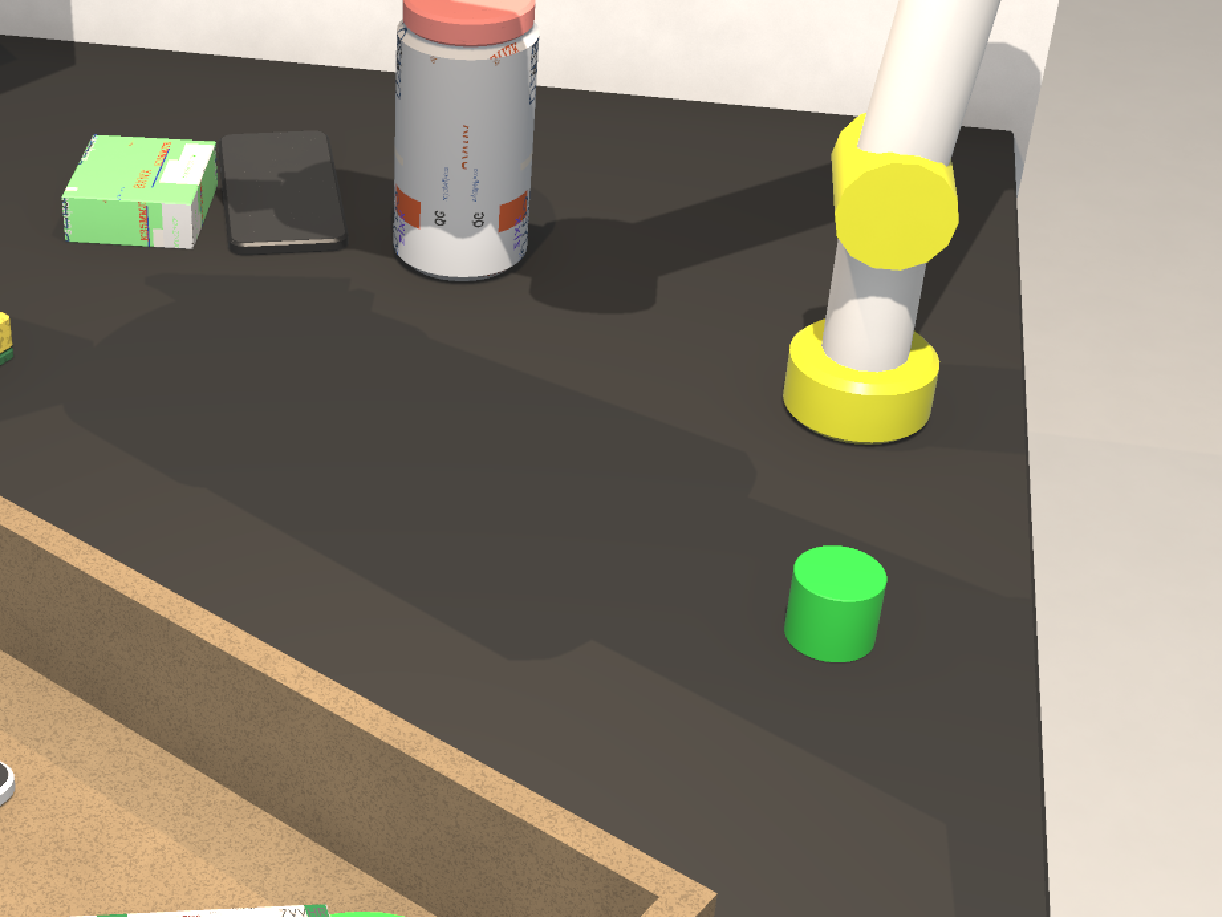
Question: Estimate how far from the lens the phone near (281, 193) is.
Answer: Depth: 123.2 cm.

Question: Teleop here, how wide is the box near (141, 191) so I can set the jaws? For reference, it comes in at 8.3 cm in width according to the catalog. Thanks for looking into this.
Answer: 8.3 cm, going by the figure you gave.

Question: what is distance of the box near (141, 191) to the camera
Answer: It's 118.8 cm away.

